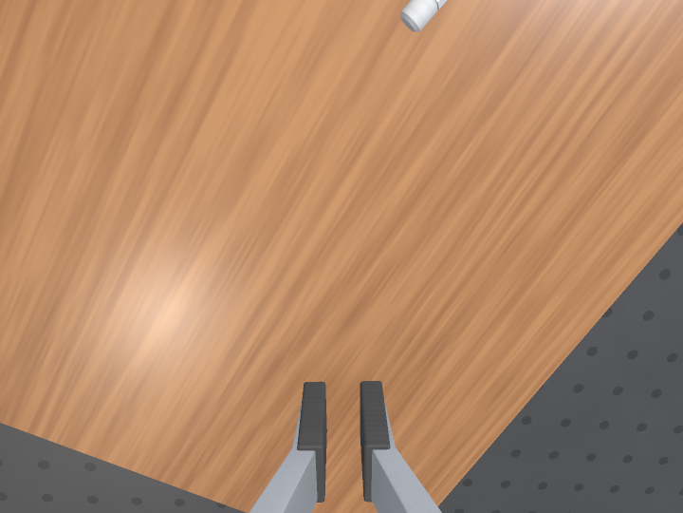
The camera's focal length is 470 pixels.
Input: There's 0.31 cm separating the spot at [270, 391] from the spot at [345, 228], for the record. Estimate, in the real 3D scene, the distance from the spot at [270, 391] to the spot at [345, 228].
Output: 0.31 cm can't be right. It looks like about 6.8 cm.
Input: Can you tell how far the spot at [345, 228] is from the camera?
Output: Approximately 15.4 cm.
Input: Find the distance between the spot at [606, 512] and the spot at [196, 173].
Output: Approximately 22.5 cm.
